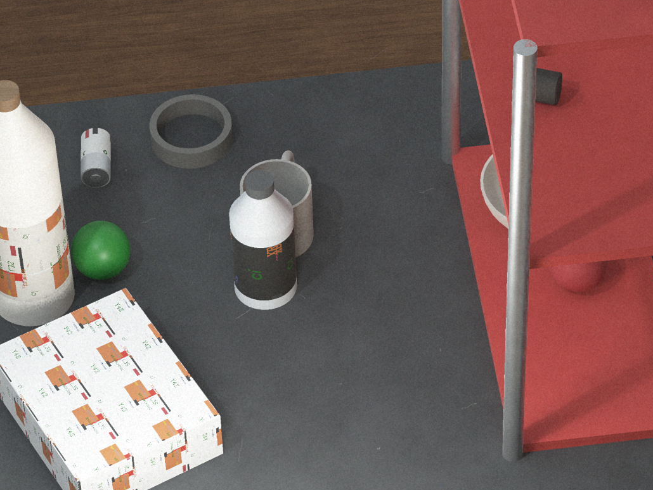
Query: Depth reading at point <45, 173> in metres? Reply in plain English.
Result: Point <45, 173> sits 3.13 meters from the camera.
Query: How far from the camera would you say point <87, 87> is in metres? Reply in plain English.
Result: The camera sees point <87, 87> at a depth of 4.86 meters.
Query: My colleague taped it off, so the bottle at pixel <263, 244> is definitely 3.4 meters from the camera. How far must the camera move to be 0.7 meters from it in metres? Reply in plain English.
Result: It works out to 2.7 meters.
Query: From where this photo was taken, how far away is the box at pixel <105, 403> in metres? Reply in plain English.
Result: Relative to the camera, the box at pixel <105, 403> sits at a depth of 3.31 meters.
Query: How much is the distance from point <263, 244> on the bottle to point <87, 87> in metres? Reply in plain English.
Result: The distance from point <263, 244> on the bottle to point <87, 87> is 1.79 meters.
